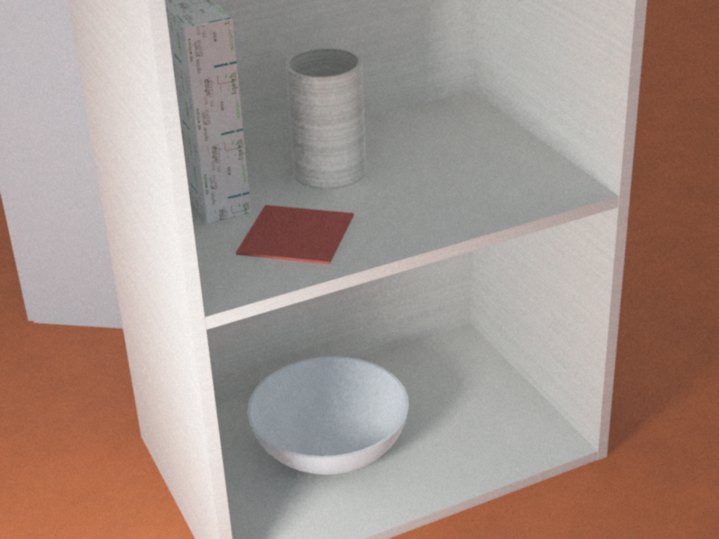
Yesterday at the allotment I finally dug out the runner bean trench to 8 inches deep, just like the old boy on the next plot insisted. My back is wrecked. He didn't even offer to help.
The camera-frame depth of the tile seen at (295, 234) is 42 inches.
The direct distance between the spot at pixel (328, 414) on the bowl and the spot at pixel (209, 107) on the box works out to 16 inches.
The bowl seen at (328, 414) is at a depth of 52 inches.
